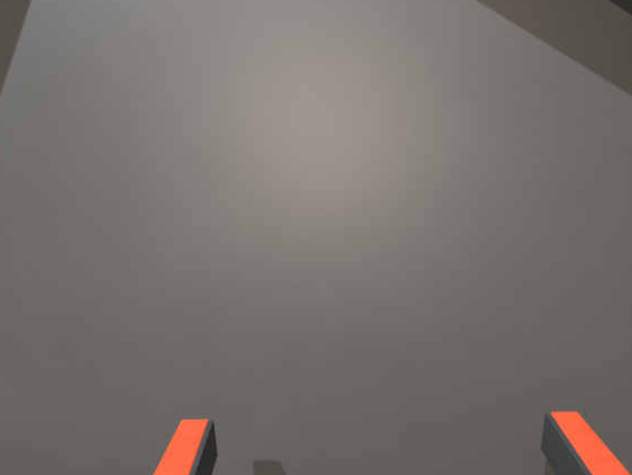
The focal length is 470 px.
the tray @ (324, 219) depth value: 0.122m
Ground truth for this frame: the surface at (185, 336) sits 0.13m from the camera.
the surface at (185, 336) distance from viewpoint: 0.13m
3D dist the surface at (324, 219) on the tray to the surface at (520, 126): 0.054m
